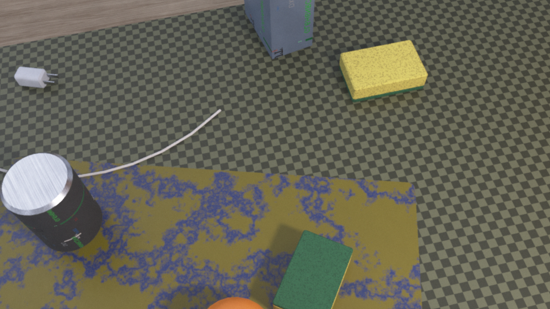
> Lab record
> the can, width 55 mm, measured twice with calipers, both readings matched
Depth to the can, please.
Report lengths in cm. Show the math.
Actual span = 5.5 cm, as given
Edge pixels: (27, 227), (78, 176)
Apparent span = √((78 - 27)² + (227 - 176)²) = 72 px
Focal length ≈ 520 px
Depth = focal length × actual span / apparent span = 520 × 5.5 / 72 = 39.7 cm
